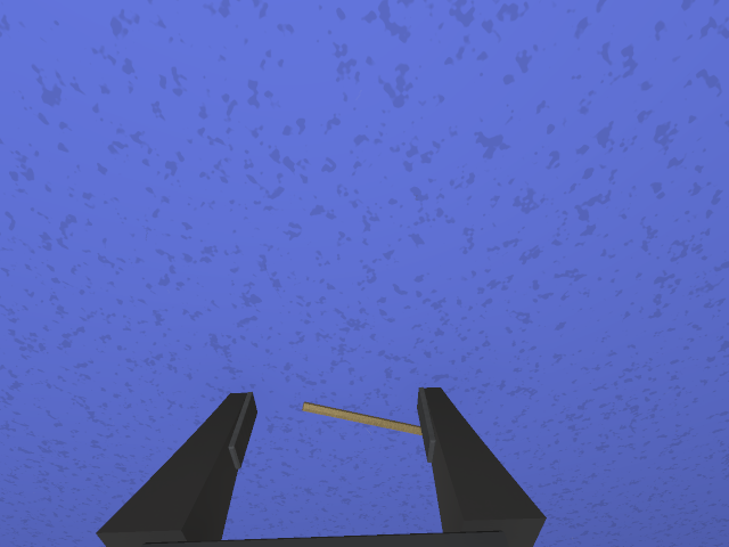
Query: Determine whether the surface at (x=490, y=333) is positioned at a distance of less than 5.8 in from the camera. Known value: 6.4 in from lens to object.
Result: no
